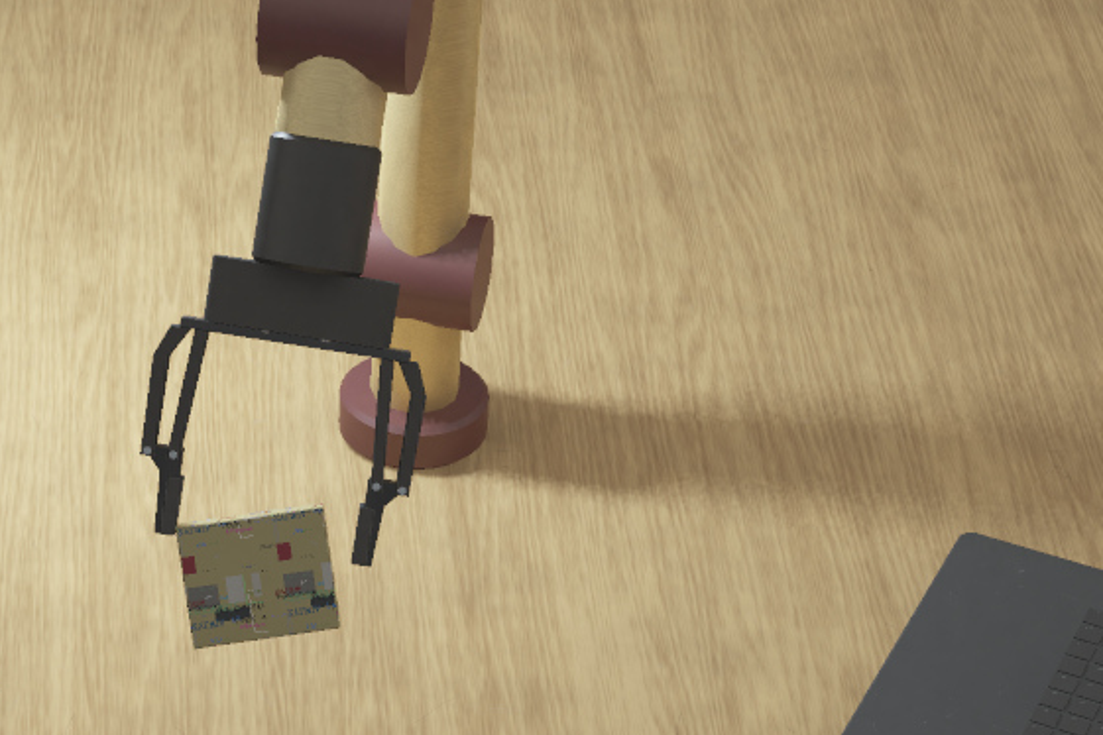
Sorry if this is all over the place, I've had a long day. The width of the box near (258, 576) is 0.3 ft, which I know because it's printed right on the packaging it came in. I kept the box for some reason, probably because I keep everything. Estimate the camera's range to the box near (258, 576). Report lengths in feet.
Approx. 7.8 ft.
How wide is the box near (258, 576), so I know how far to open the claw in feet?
0.3 ft.
